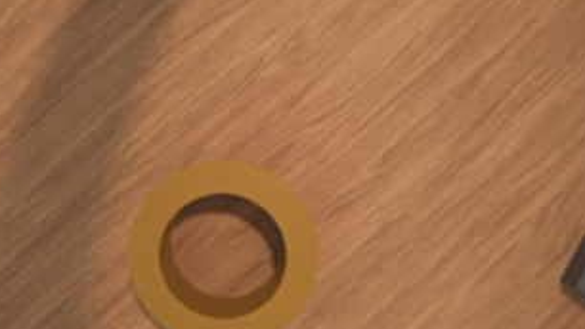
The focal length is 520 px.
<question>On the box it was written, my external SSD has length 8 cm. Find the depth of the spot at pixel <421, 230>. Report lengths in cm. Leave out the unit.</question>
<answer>35.9</answer>
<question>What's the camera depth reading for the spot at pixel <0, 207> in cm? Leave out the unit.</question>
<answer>33.6</answer>
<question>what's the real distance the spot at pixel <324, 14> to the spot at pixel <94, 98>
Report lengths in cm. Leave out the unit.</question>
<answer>16.8</answer>
